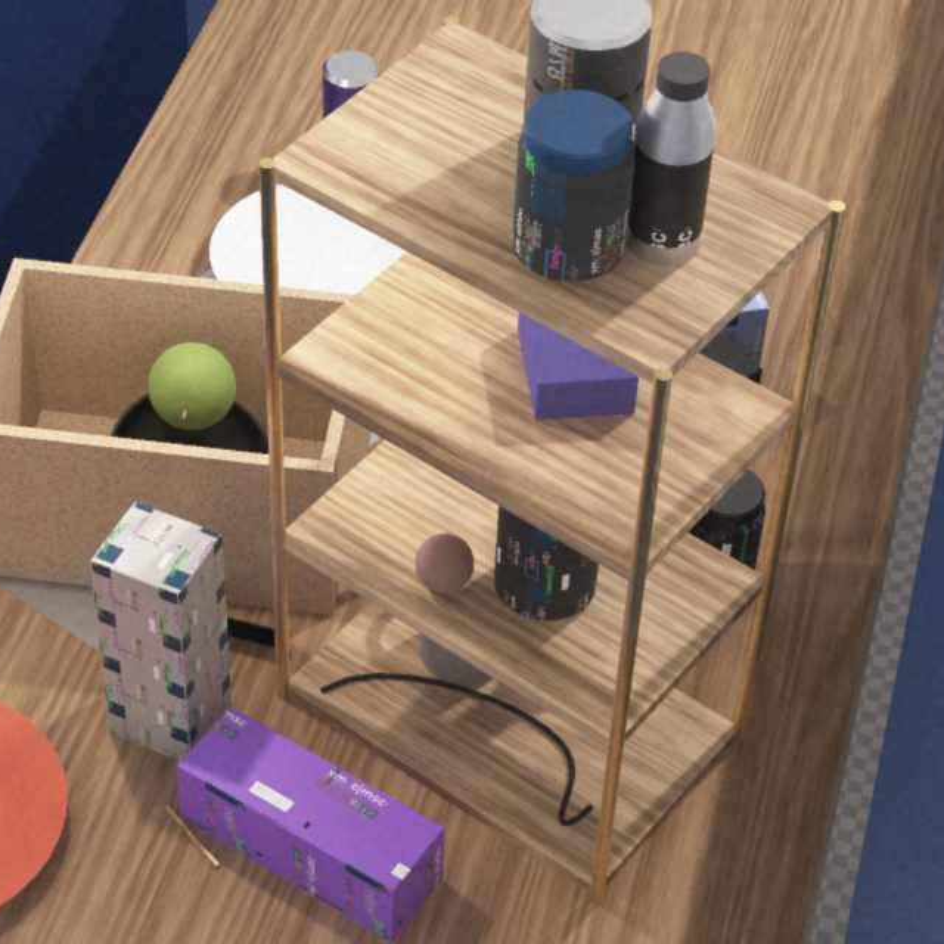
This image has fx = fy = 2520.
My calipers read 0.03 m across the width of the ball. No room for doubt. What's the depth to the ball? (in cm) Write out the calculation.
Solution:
True span = 3.0 cm (as stated)
Endpoints: (415, 563), (474, 563)
Span in pixels = 474 - 415 = 59 px
Distance from the camera = focal length * true span / span in pixels = 2520 * 3.0 / 59 = 128.1 cm
